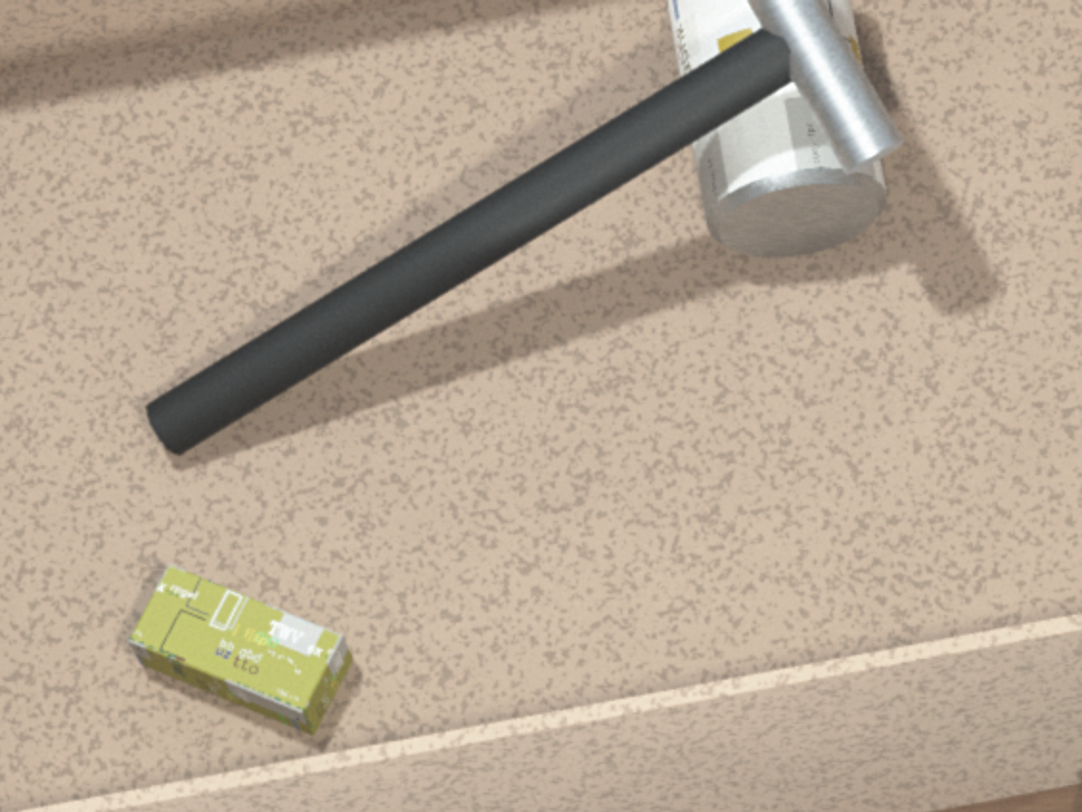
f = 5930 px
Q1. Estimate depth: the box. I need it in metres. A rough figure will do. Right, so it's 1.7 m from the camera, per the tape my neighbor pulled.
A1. 1.7 m

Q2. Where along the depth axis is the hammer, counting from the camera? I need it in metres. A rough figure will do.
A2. 1.7 m

